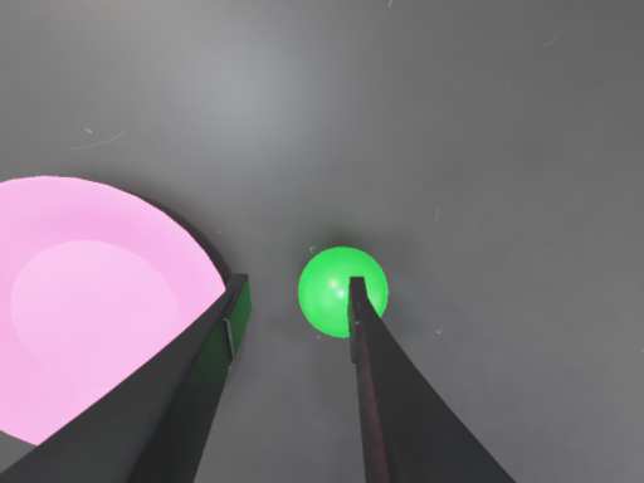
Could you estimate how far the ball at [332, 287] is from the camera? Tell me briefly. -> The depth is 7.8 inches.
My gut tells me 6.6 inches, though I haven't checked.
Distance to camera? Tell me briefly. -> Roughly 7.8 inches from the viewpoint.
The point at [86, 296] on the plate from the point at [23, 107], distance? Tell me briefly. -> Roughly 5.7 inches.
